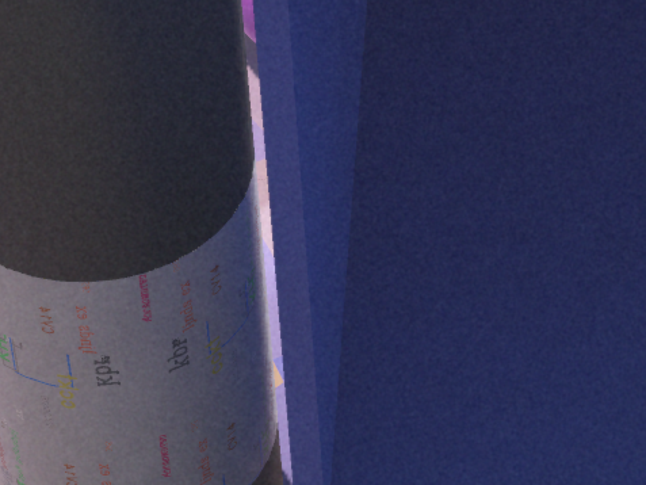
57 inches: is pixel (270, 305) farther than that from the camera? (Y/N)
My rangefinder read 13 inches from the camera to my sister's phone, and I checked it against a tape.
N.

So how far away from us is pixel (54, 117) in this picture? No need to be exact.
The distance from the camera to pixel (54, 117) is 37 inches.

